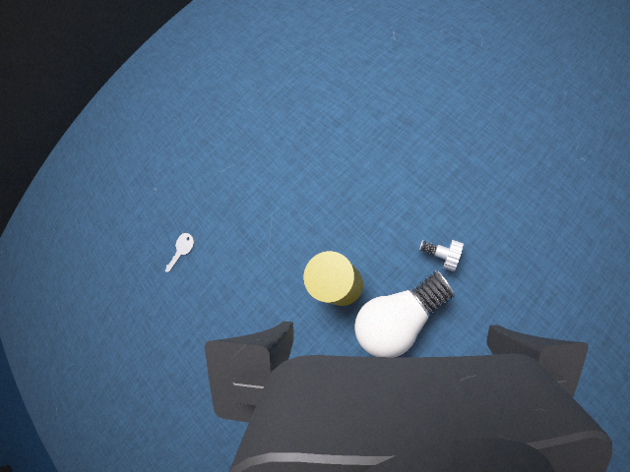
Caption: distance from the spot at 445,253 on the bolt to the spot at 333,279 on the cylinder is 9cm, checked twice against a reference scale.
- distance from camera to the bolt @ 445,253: 25cm
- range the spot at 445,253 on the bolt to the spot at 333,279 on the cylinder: 9cm
